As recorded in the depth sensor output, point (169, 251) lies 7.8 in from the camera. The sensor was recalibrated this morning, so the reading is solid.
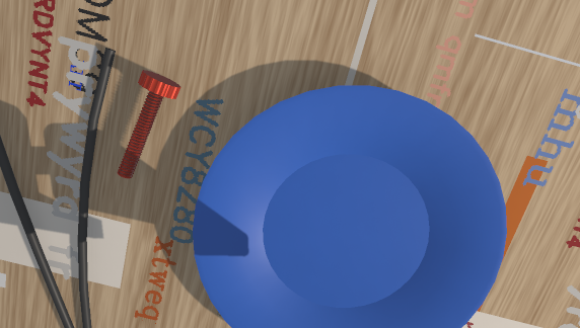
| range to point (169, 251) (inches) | 7.8 |
